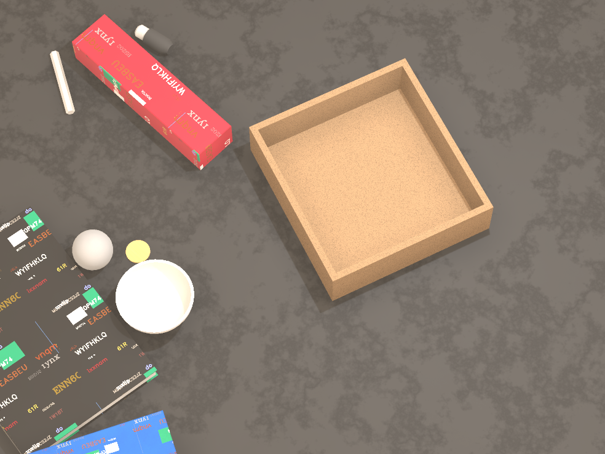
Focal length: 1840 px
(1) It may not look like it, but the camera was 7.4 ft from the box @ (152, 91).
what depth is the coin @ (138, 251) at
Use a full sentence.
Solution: Measured from the camera, the coin @ (138, 251) is 7.3 ft away.
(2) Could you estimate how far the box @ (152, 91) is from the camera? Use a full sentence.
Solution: The range from the camera to the box @ (152, 91) is 7.4 ft.
